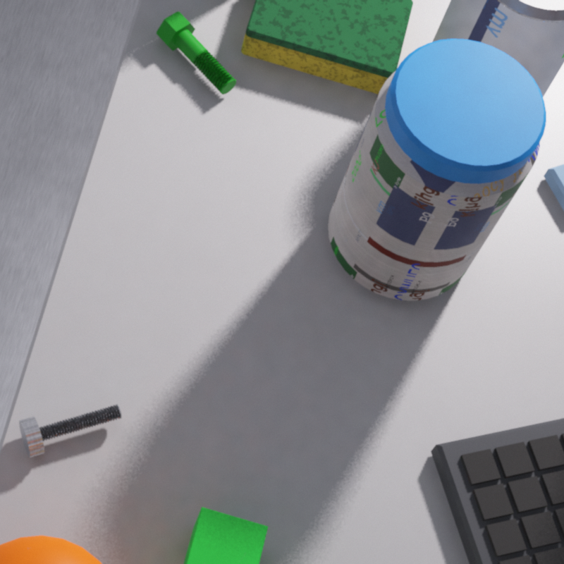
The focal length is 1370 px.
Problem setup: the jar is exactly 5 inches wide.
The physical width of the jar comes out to 5 inches.
